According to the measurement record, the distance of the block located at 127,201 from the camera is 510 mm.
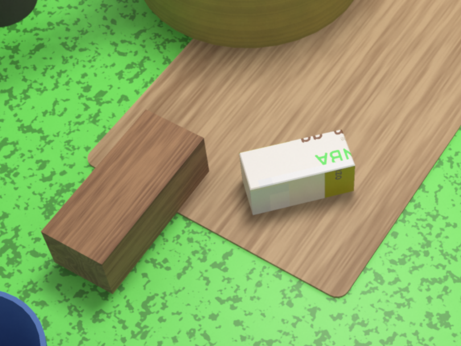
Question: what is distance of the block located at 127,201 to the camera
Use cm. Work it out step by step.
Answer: Depth = 51.0 cm (given)
So the depth is 51.0 cm.
